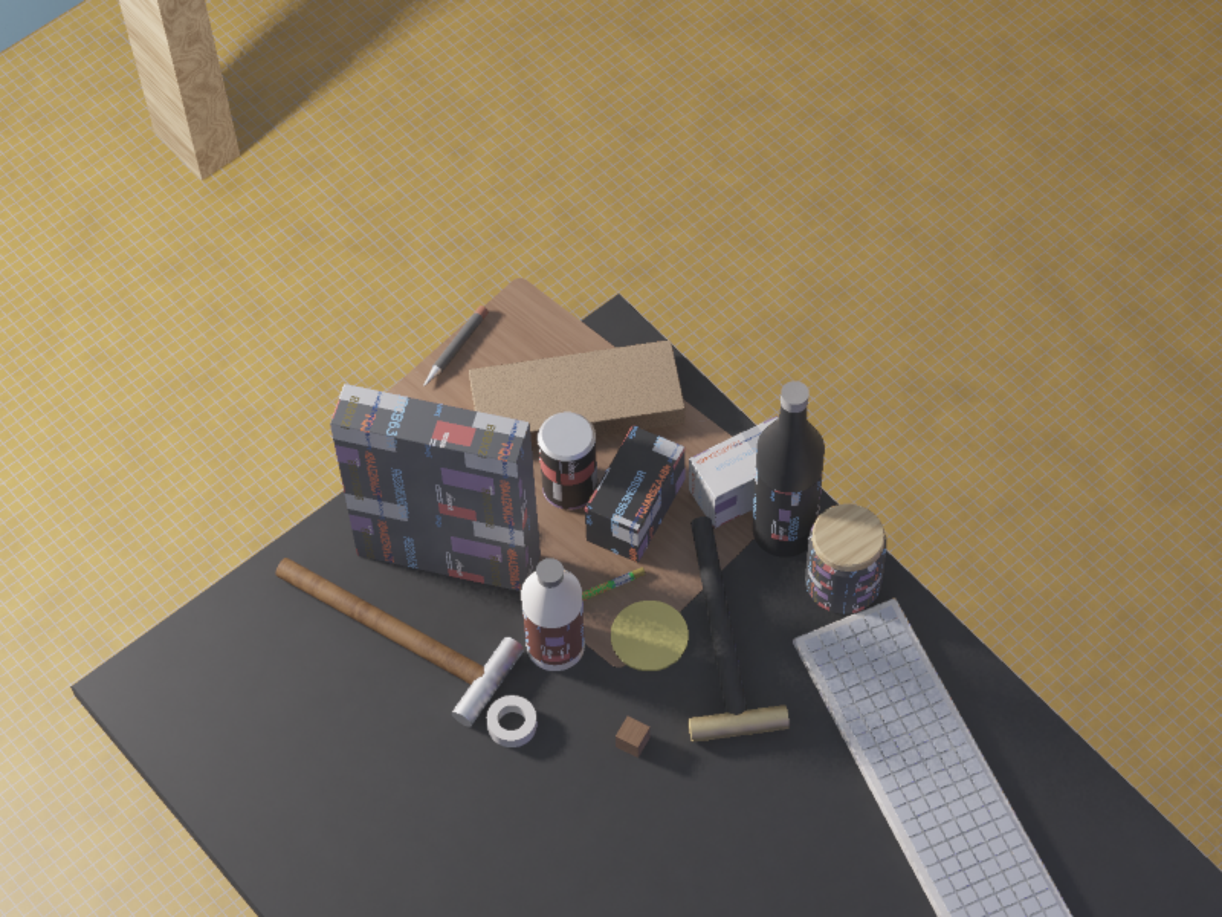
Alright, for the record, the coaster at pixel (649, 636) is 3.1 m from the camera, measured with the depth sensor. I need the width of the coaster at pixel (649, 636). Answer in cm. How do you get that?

Depth = 310.0 cm (as stated)
Edges: (611, 635), (688, 635)
Apparent span = 688 - 611 = 77 px
Focal length ≈ 2670 px
Physical span = depth × apparent span / focal length = 310.0 × 77 / 2670 = 8.9 cm
